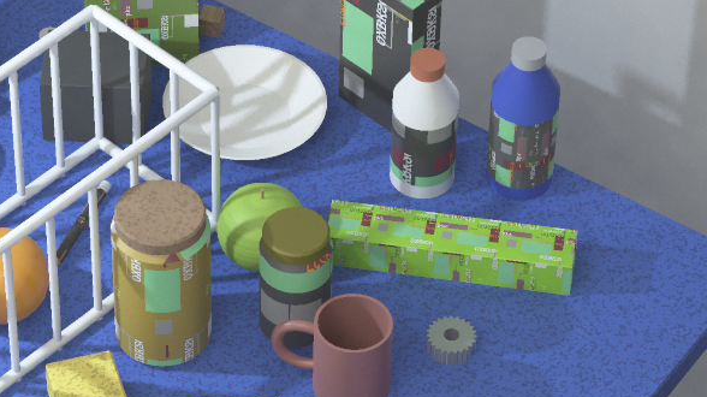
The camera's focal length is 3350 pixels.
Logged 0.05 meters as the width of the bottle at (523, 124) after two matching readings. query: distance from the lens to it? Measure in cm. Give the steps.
True span: about 5.0 cm (given)
Opposite edges: (489, 115), (556, 121)
Span in pixels = sqrt((556 - 489)^2 + (121 - 115)^2) = 67 px
Distance = focal length * true span / span in pixels = 3350 * 5.0 / 67 = 250.0 cm
